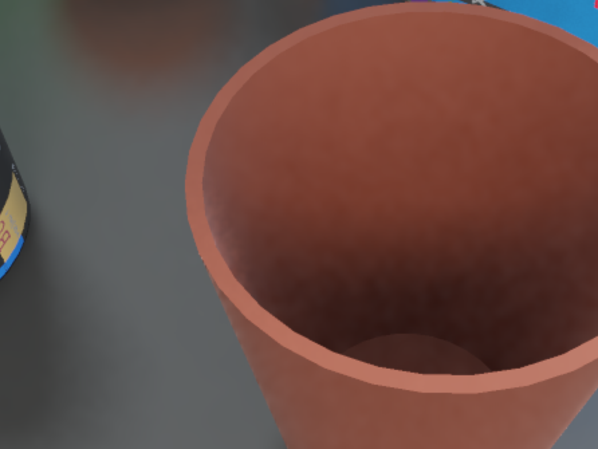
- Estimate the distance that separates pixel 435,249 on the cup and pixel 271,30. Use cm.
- 13.9 cm
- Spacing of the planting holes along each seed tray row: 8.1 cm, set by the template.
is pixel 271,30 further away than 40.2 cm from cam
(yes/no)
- no
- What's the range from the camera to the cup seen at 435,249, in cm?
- 24 cm
